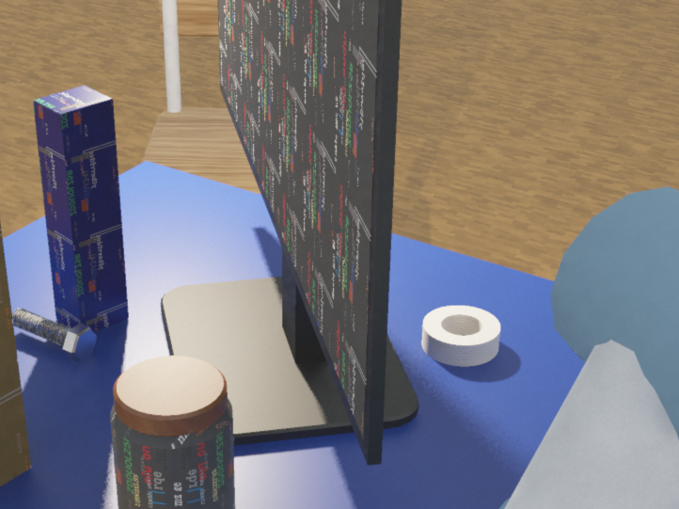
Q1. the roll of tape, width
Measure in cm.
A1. 5.8

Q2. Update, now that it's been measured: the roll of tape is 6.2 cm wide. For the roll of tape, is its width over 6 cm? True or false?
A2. True.

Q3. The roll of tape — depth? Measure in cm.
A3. 109.3

